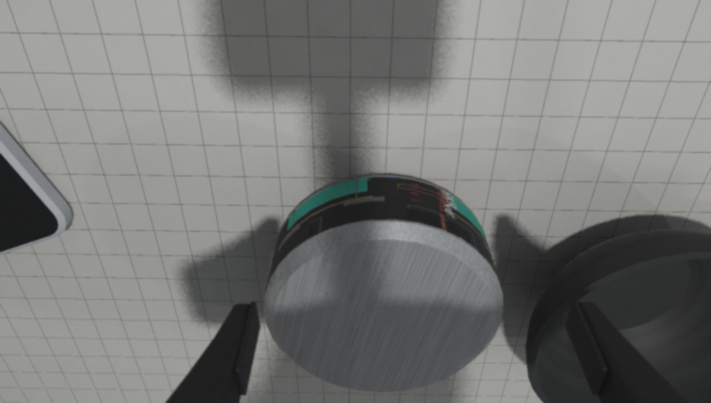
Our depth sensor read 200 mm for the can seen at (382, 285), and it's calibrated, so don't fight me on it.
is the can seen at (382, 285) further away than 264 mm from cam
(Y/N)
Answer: N
